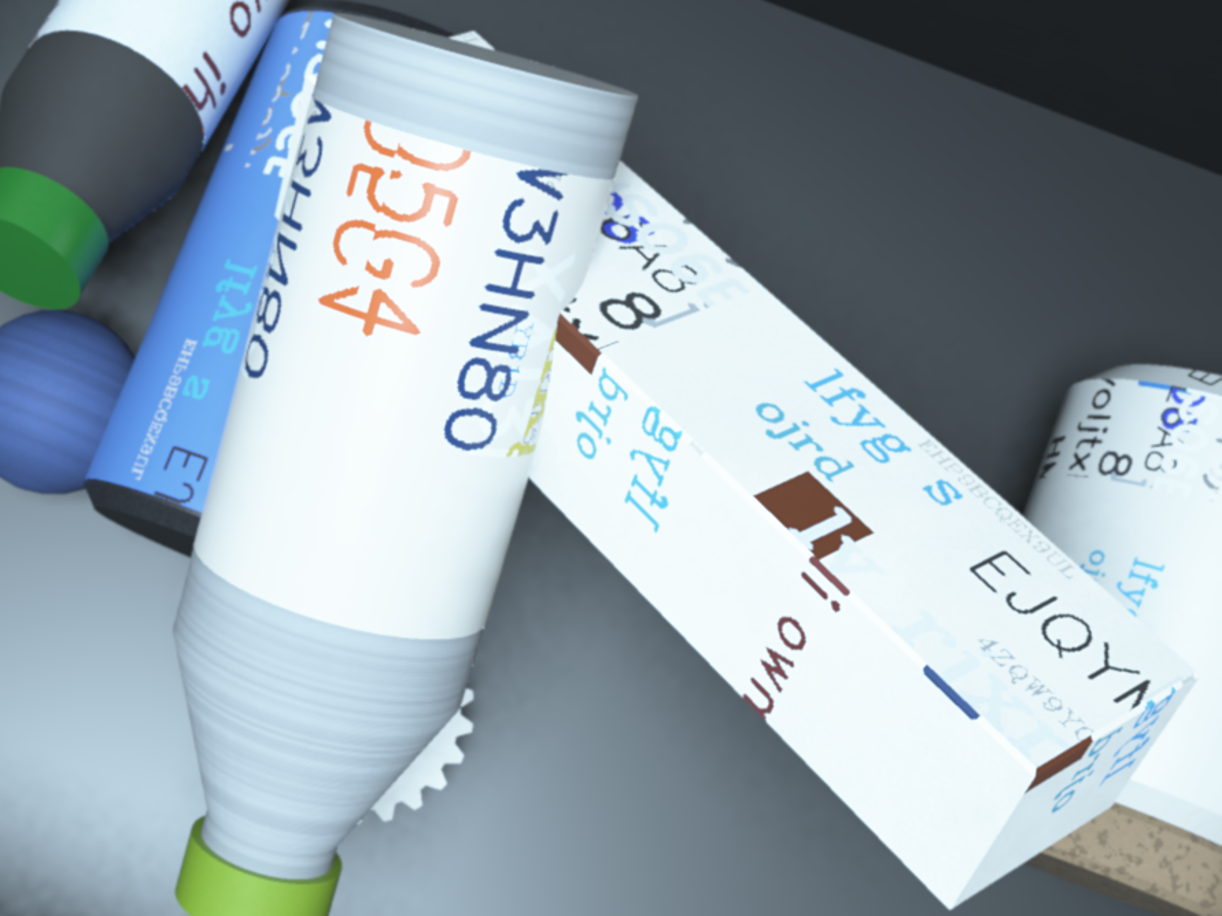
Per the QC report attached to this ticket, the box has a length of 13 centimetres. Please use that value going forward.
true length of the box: 13 centimetres
